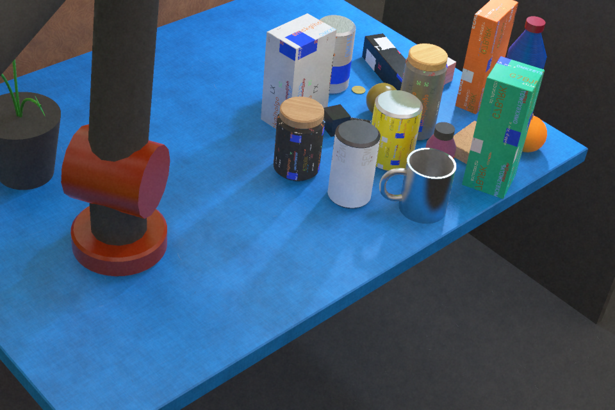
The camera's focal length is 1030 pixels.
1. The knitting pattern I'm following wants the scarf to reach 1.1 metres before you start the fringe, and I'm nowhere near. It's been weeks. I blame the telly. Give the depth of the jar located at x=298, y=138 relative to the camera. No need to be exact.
around 1.5 metres
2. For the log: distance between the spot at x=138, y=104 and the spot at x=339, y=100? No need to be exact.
around 0.6 metres
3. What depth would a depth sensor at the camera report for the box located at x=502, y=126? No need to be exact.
around 1.5 metres
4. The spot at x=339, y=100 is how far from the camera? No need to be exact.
around 1.8 metres
